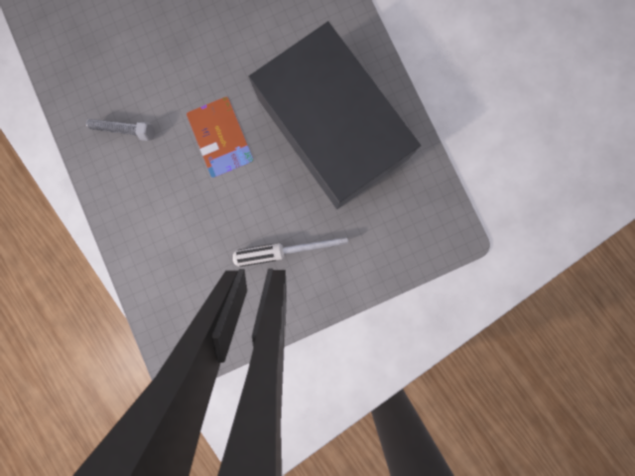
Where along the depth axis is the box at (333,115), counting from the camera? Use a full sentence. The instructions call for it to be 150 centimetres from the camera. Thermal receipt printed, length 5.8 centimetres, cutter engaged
The range from the camera to the box at (333,115) is 28.6 centimetres.
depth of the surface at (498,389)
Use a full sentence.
The camera sees the surface at (498,389) at a depth of 89.5 centimetres.
